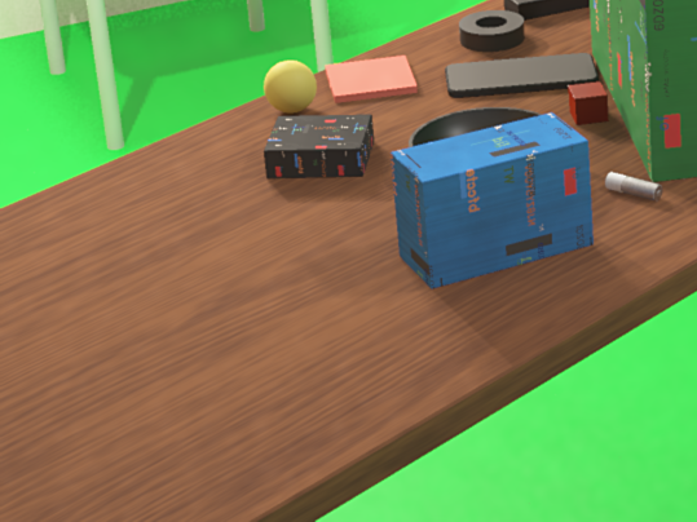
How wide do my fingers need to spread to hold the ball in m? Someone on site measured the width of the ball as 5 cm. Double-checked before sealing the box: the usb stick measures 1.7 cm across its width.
0.05 m.
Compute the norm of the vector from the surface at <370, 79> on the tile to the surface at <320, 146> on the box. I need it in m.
0.21 m.
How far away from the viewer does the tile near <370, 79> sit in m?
2.34 m.
